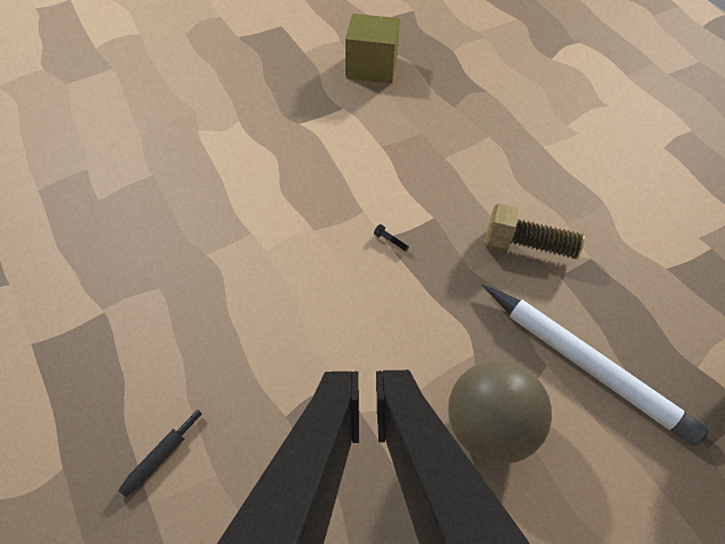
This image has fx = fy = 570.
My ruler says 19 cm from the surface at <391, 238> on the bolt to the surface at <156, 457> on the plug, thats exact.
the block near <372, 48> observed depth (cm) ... 44.1
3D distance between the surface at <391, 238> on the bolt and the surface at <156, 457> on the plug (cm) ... 19
